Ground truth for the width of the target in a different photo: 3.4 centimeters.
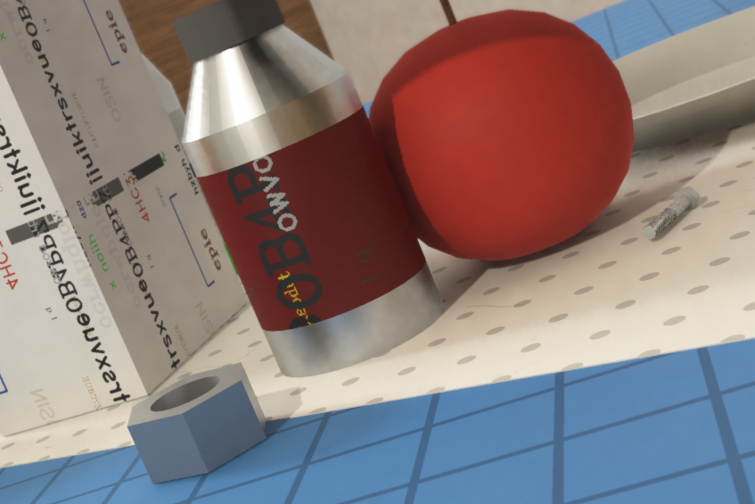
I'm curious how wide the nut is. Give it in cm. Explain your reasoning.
Distance from the camera ≈ 34.9 cm
Endpoints: (138, 451), (256, 398)
Apparent size = √((256 − 138)² + (451 − 398)²) = 129 px
Focal length ≈ 1350 px
True size = distance from the camera × apparent size ÷ focal length = 34.9 × 129 ÷ 1350 = 3.3 cm
